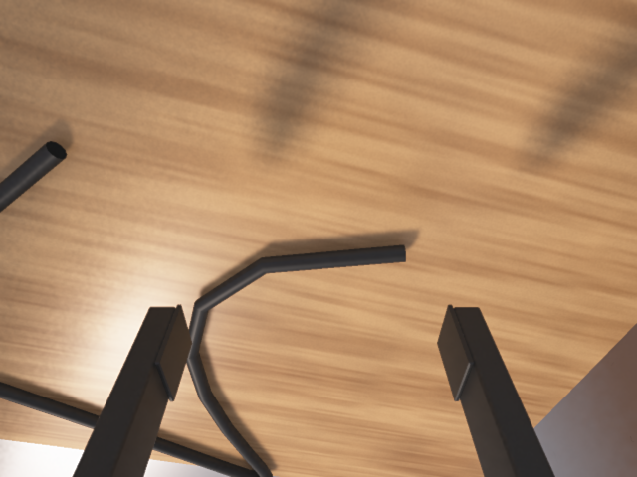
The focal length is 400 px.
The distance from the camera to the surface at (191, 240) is 0.15 m.
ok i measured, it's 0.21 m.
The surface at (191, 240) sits 0.21 m from the camera.
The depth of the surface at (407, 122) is 0.18 m.
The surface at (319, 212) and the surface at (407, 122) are 0.06 m apart.
